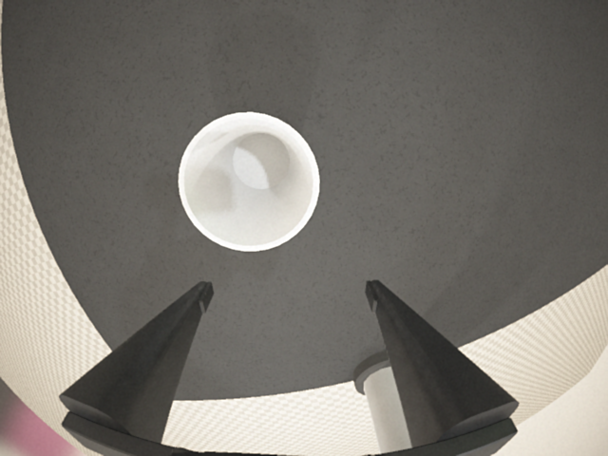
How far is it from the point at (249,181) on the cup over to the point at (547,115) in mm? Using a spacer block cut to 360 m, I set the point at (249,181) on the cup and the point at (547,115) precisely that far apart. It looks closer to 358 mm, so I'd double-check that 360 m.
